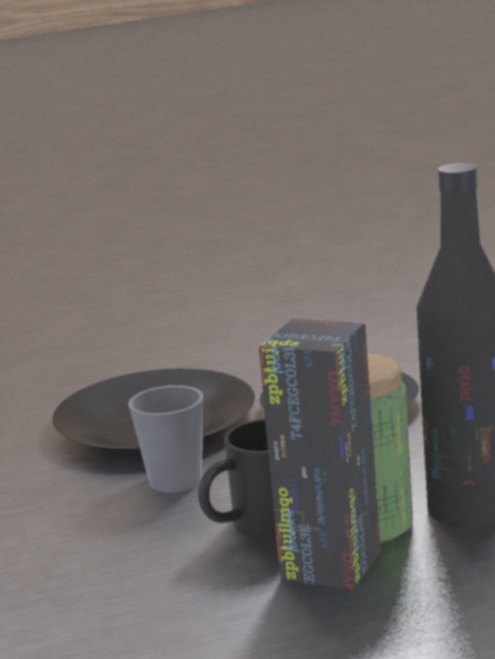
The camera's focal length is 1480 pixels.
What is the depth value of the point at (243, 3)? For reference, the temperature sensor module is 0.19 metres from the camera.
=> 4.604 metres
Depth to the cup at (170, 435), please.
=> 1.339 metres
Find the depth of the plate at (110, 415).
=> 1.548 metres
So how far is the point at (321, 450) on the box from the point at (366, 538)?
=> 0.101 metres
